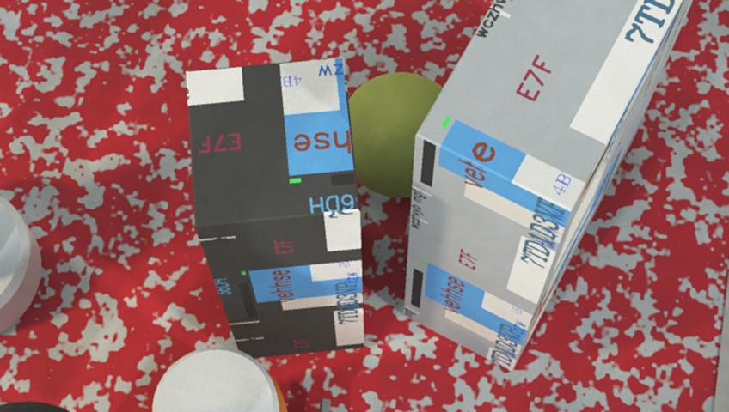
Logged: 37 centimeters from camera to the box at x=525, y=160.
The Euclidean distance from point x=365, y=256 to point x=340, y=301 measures 7.3 centimeters.
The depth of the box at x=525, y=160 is 37 centimeters.
